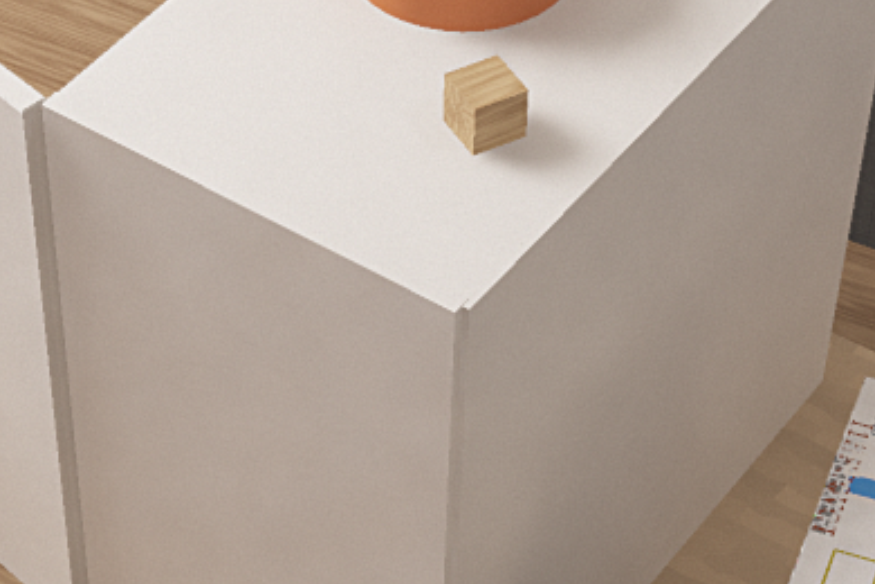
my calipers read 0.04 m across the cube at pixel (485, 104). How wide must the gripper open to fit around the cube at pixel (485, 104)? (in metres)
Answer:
0.04 m
